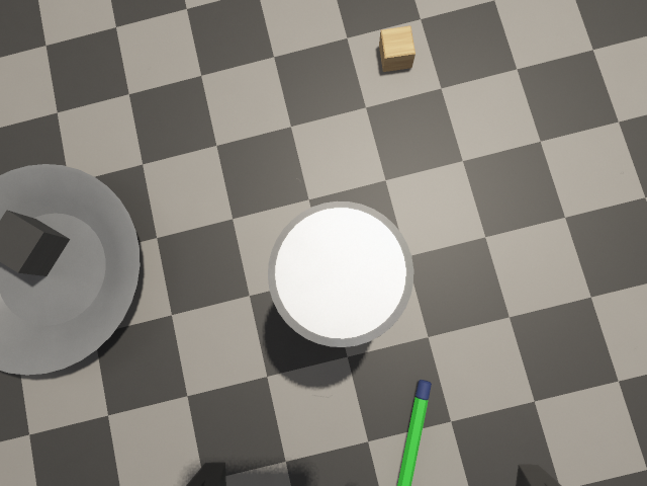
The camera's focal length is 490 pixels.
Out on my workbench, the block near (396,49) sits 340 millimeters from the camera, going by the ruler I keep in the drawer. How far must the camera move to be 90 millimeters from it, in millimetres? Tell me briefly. It works out to 250 millimeters.
